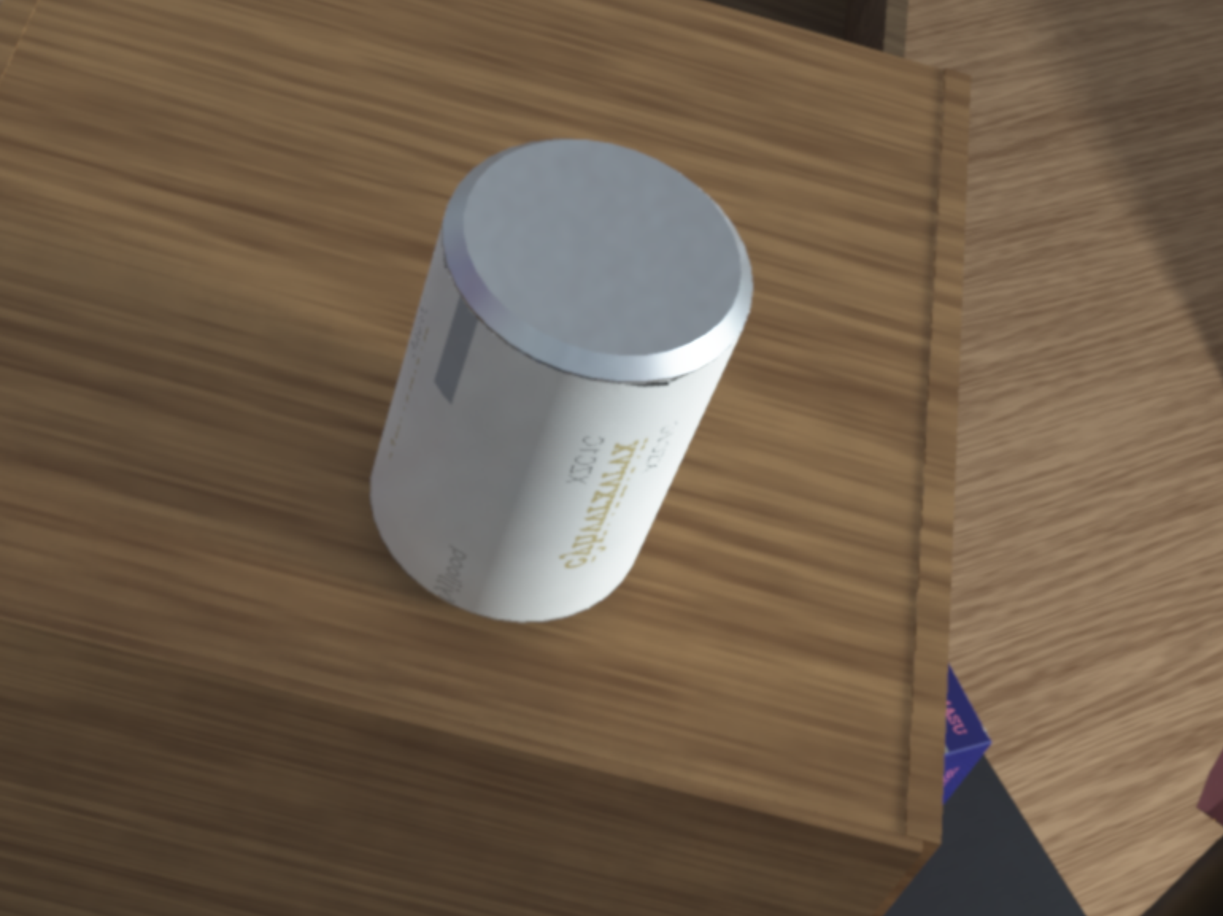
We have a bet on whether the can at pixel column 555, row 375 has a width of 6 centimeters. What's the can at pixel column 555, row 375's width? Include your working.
Distance: about 51.4 cm
Edges: (410, 341), (697, 423)
Span in pixels = sqrt((697 - 410)^2 + (423 - 341)^2) = 298 px
Focal length: about 2170 px
Actual span = distance * span in pixels / focal length = 51.4 * 298 / 2170 = 7.1 cm
